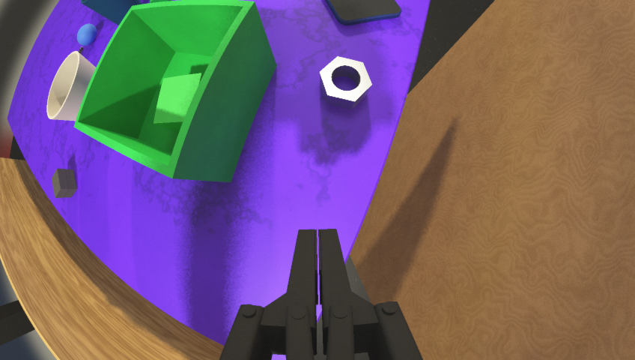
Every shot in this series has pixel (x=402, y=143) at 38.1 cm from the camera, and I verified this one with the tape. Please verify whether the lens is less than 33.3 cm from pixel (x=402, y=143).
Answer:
No.
